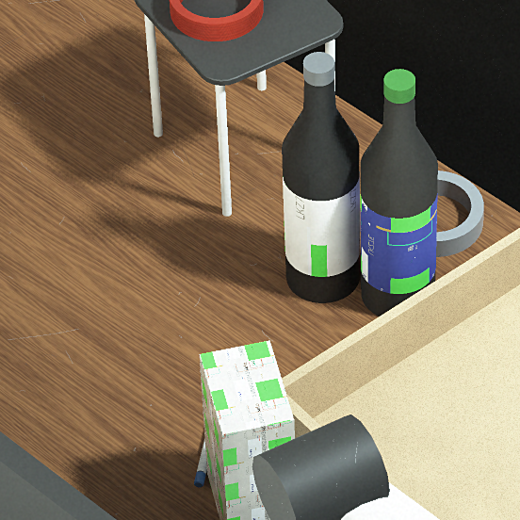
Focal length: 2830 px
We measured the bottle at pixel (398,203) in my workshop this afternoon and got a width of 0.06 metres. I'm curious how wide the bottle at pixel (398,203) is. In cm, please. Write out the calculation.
Physical span = 6.0 cm (given)
No estimate is needed, so the answer is 6.0 cm.
